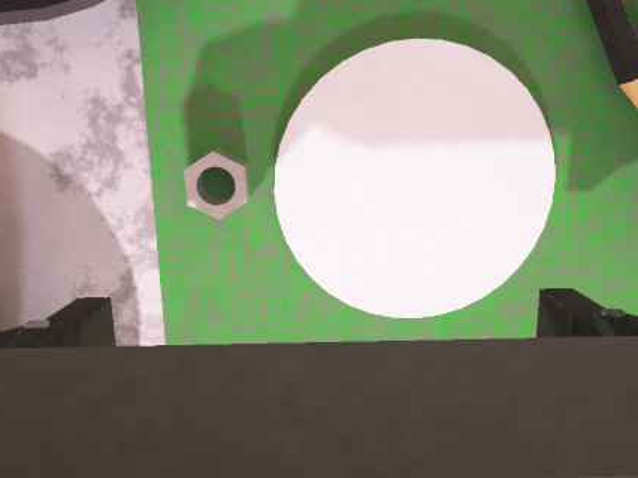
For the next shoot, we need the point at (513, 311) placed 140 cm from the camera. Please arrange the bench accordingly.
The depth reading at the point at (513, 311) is 21 cm.
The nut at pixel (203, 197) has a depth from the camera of 19 cm.
